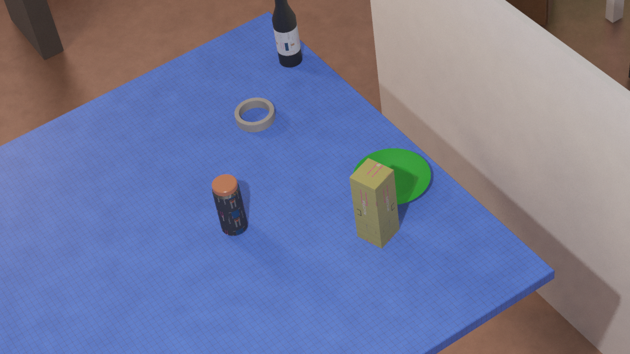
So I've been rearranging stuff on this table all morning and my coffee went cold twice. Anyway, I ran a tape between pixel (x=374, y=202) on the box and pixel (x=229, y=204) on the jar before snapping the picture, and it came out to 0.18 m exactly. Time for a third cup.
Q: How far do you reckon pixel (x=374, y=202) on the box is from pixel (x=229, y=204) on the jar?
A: 0.18 m
